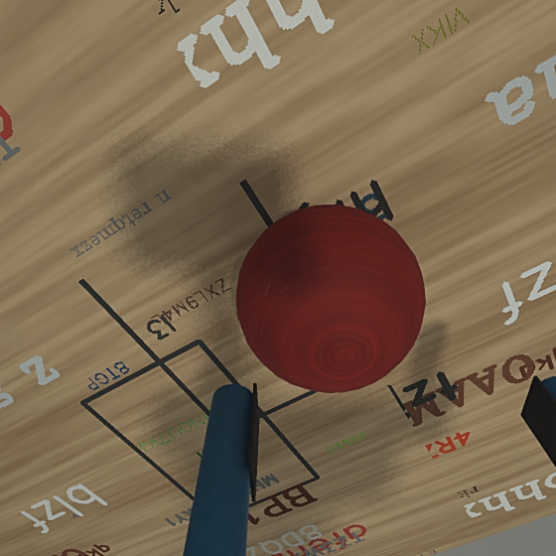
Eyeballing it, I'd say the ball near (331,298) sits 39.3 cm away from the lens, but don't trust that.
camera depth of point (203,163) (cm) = 15.9
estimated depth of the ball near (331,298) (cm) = 11.7
